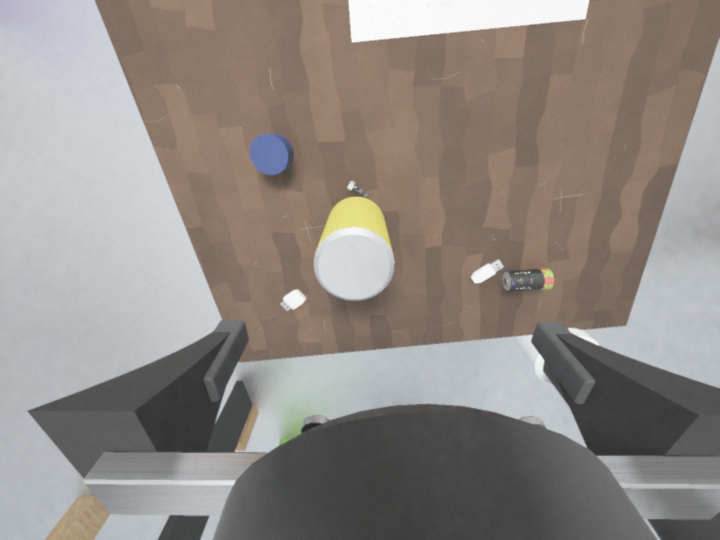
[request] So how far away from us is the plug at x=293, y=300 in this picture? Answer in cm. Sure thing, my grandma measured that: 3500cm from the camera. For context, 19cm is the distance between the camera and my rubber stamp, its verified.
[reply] It looks closer to 38.5cm, so I'd double-check that 3500cm.
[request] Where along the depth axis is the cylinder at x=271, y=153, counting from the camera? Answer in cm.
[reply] 28.8cm.
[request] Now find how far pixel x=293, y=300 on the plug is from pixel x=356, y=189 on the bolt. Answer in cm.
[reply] 16.5cm.
